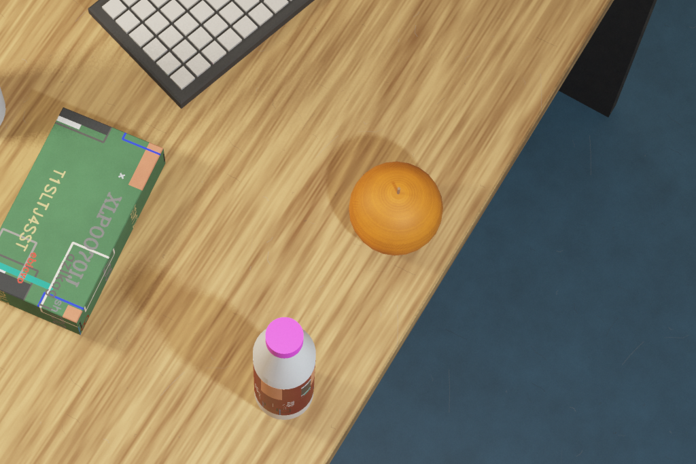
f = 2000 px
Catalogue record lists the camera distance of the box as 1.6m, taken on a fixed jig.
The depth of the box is 1.6m.
